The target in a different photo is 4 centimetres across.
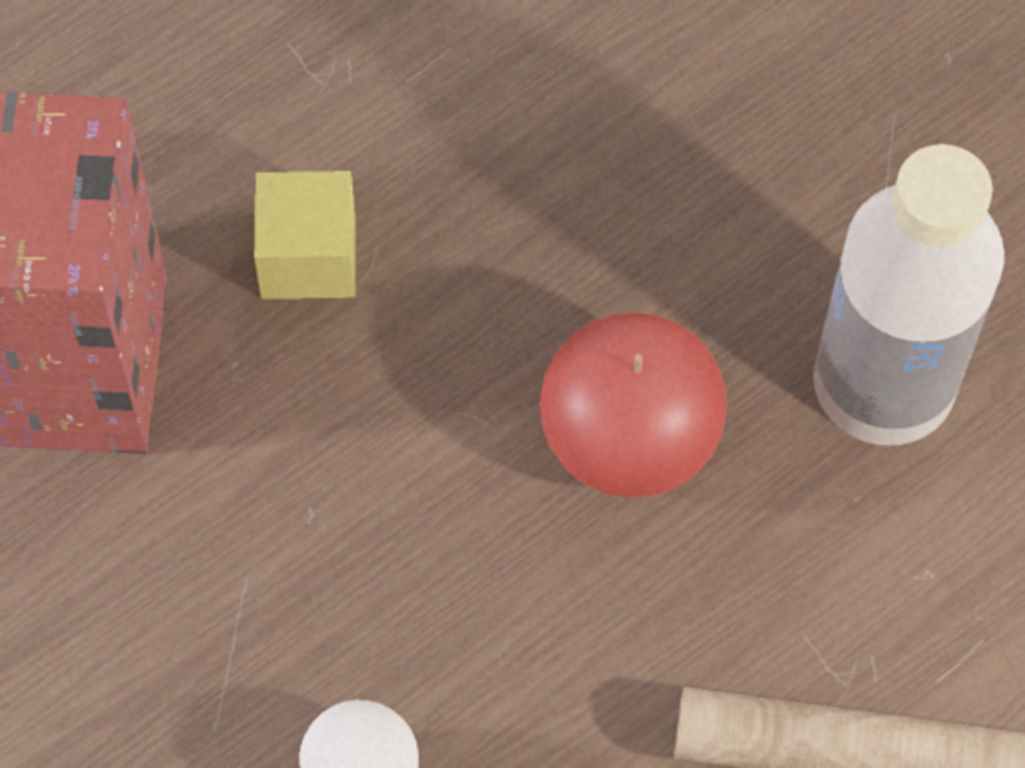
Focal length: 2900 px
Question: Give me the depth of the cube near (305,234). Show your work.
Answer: Actual size ≈ 3.5 cm
Edges: (255, 235), (353, 235)
Size in the image = 353 - 255 = 98 px
Depth = focal length · actual size / size in the image = 2900 · 3.5 / 98 = 103.6 cm
